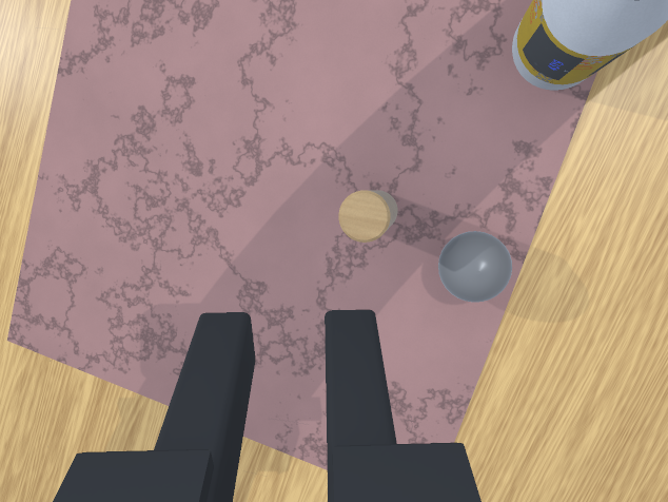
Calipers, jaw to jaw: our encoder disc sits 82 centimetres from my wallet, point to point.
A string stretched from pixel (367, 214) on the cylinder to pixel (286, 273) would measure 10.1 centimetres.
